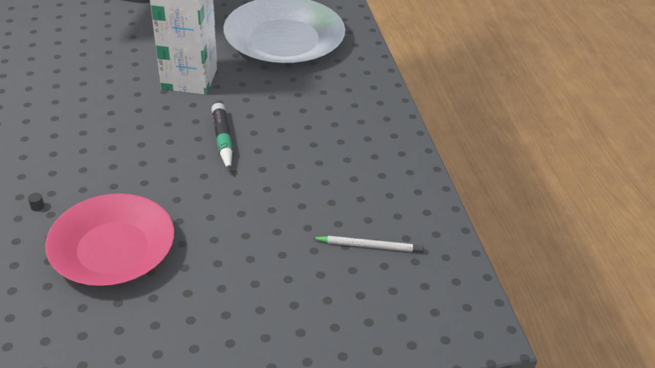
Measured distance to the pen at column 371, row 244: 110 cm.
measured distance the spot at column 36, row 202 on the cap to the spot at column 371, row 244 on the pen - 46.5 cm.
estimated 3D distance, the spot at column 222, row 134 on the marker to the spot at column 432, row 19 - 189.4 cm.
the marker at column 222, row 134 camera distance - 123.6 cm.
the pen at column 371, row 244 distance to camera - 110 cm.
